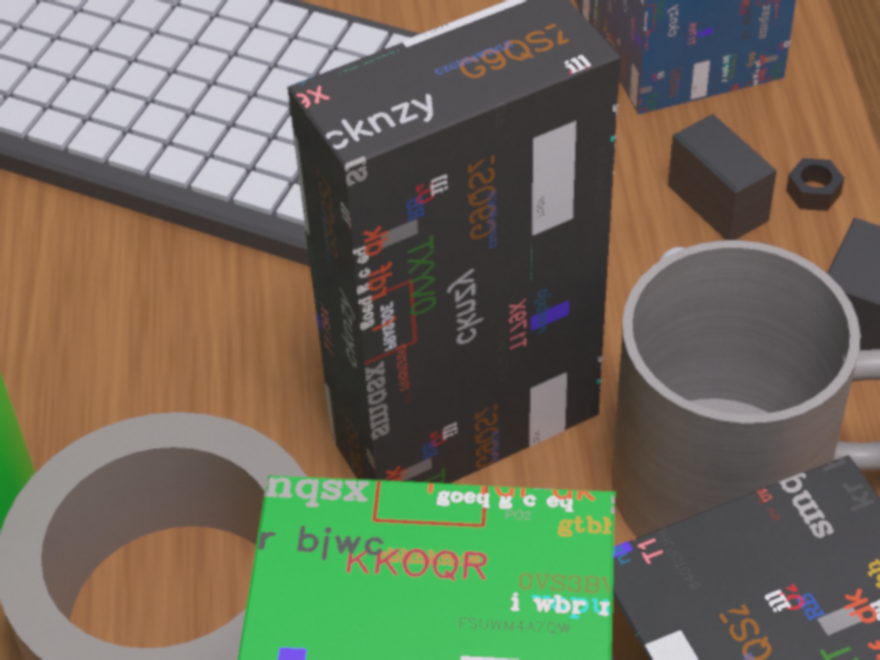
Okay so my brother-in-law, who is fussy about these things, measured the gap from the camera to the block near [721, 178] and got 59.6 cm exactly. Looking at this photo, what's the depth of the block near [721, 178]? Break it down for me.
Depth = 59.6 cm (from the question)
So the depth is 59.6 cm.
